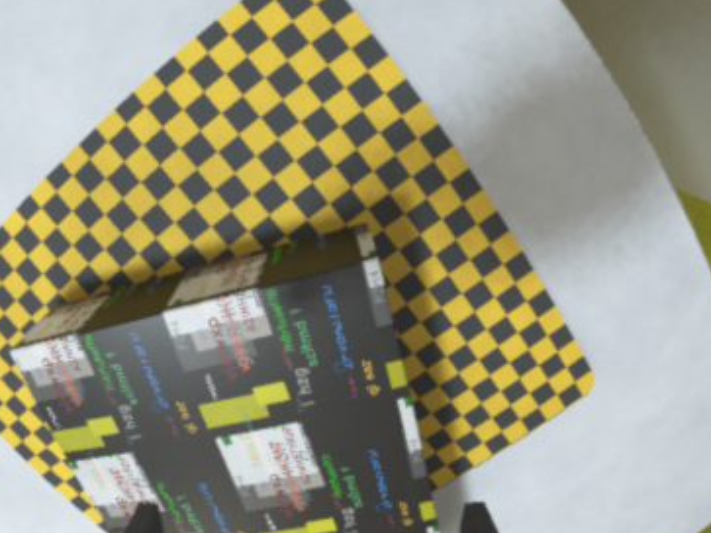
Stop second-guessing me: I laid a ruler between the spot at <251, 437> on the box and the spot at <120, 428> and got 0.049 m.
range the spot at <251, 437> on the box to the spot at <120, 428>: 0.049 m.
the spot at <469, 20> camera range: 0.189 m.
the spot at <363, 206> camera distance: 0.209 m.
